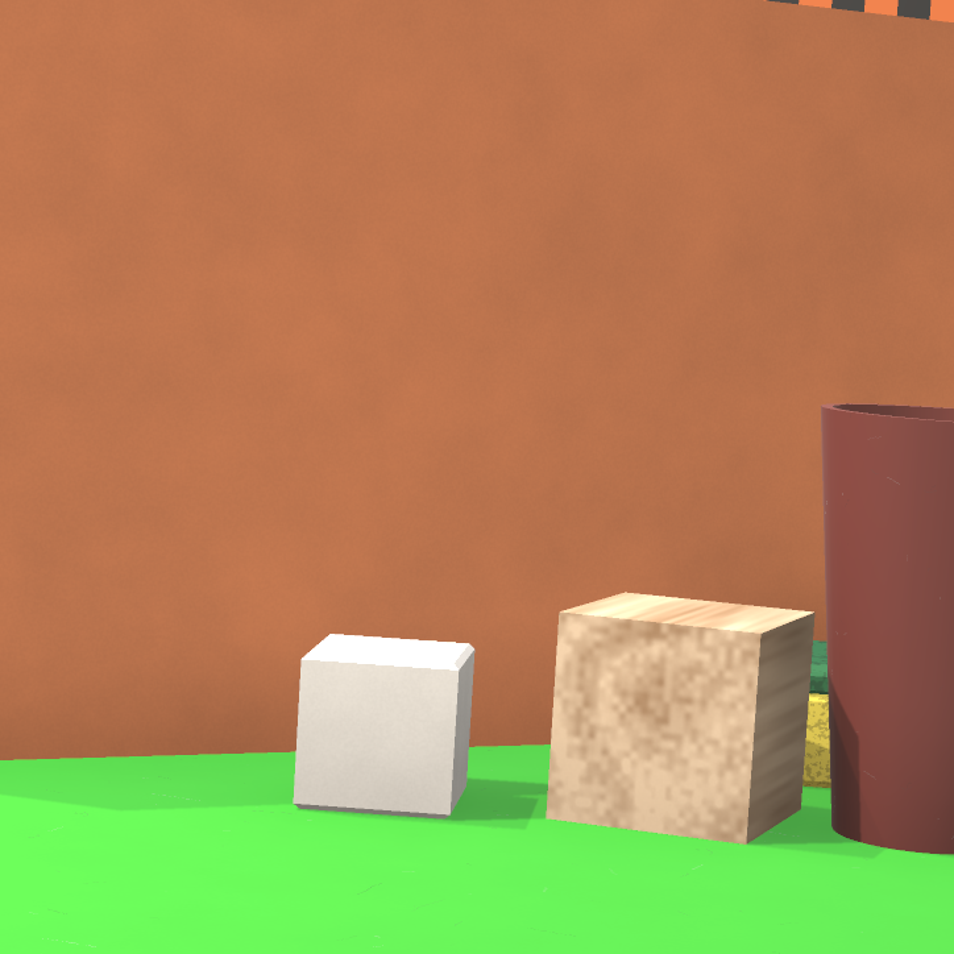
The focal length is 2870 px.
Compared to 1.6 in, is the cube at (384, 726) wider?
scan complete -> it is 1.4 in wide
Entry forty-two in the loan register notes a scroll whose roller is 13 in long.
no

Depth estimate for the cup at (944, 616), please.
22.5 in

